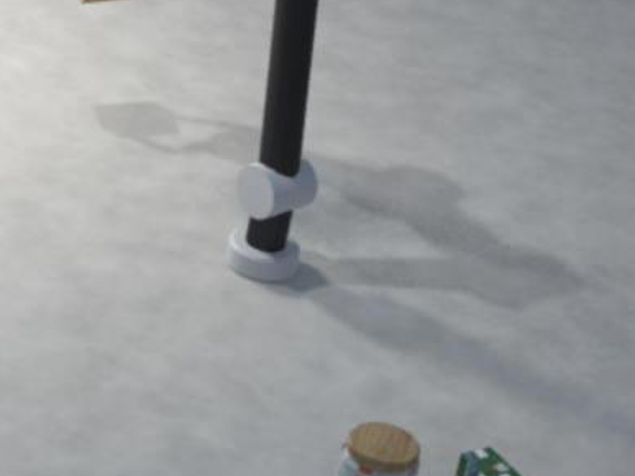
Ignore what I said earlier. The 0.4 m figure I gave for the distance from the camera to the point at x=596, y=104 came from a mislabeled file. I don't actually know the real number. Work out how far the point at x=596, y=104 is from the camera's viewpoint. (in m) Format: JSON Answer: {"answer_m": 4.1}
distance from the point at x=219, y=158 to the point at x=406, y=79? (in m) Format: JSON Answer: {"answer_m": 0.5}
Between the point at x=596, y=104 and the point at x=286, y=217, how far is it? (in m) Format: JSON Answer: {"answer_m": 0.9}
